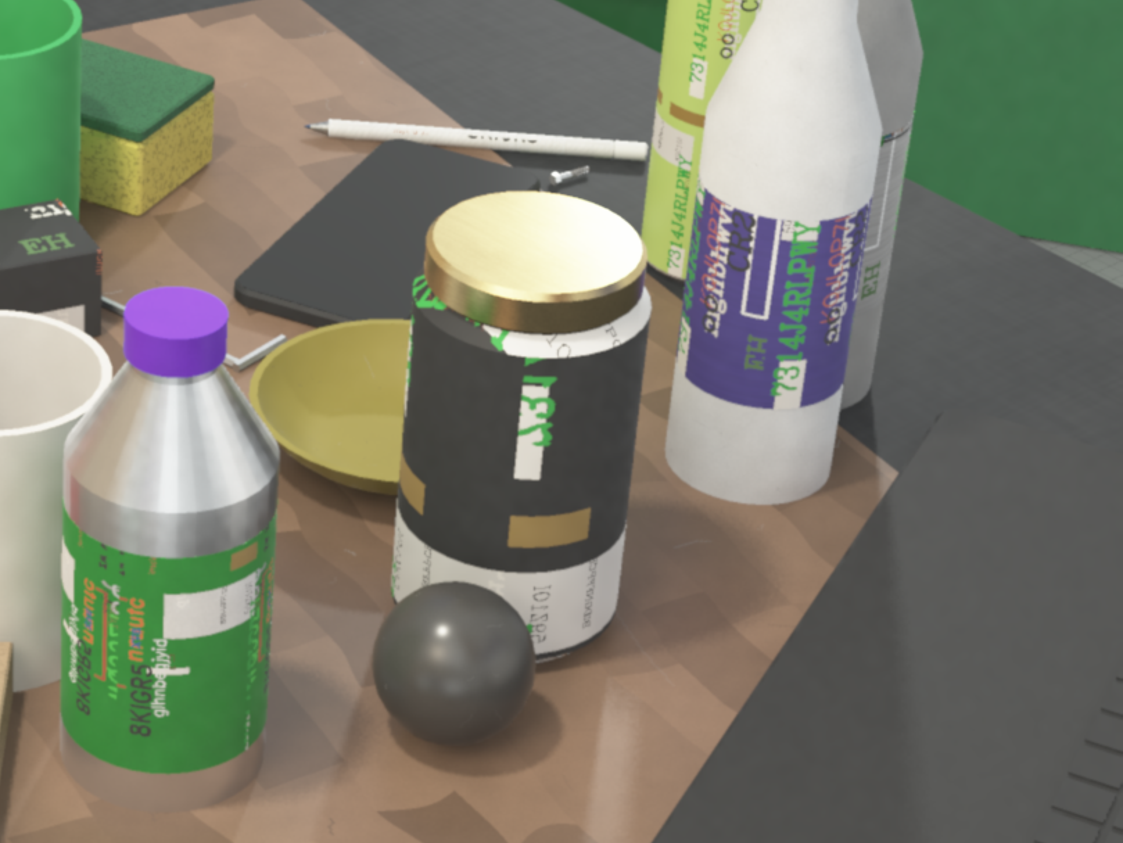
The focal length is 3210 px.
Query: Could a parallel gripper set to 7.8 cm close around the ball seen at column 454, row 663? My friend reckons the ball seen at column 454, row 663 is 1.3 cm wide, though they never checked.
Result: Yes.
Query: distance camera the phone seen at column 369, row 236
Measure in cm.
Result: 128.4 cm.
